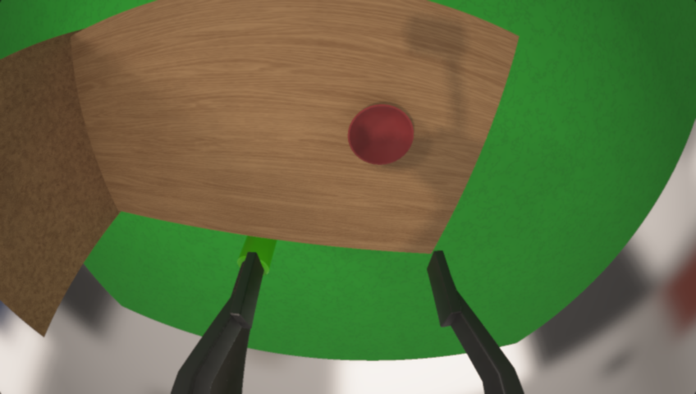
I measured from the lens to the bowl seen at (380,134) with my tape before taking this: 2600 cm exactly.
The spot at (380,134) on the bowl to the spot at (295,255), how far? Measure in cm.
around 165.9 cm
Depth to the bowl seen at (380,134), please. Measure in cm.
It looks closer to 39.9 cm, so I'd double-check that 2600 cm.
